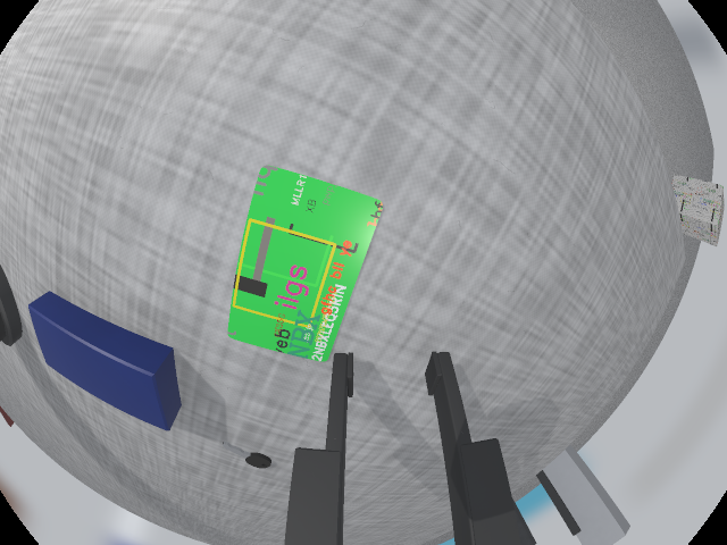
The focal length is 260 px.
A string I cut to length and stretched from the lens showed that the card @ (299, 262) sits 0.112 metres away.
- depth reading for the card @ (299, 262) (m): 0.112
